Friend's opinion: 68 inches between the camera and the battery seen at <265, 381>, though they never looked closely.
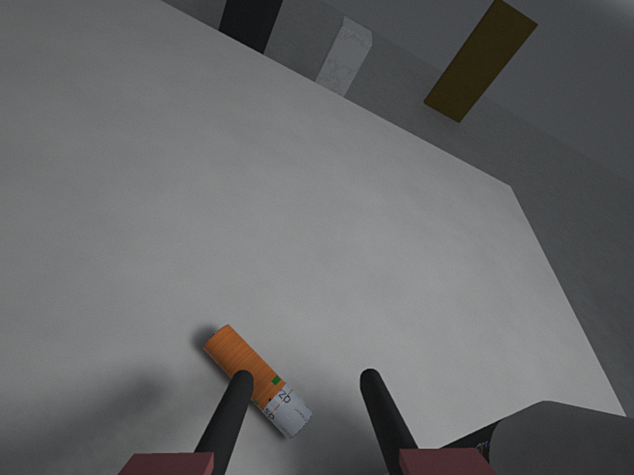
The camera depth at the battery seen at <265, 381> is 8 inches.
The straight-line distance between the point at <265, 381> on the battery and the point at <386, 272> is 6 inches.
